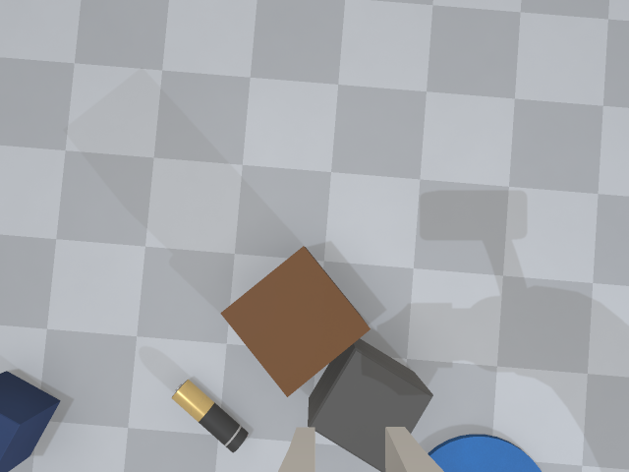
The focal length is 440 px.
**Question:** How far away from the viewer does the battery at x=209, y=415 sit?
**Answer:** 26.3 cm.

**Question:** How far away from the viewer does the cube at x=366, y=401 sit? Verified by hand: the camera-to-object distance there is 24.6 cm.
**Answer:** 24.6 cm.

